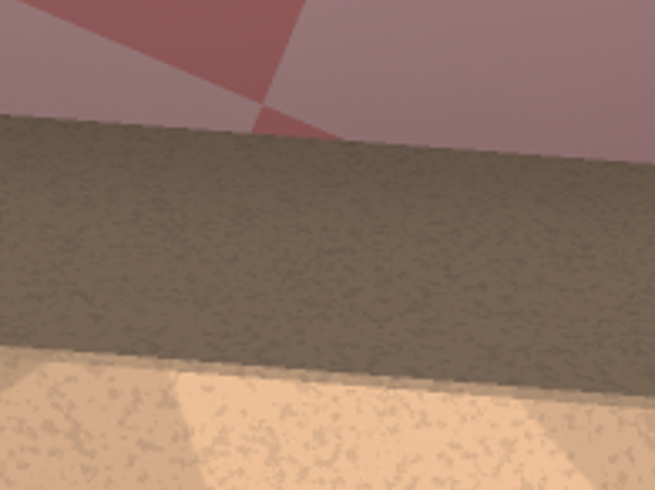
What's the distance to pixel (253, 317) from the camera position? 0.167 metres.
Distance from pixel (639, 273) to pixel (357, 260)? 0.029 metres.
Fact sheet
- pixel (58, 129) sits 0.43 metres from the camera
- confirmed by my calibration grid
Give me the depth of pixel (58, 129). 0.43 metres.
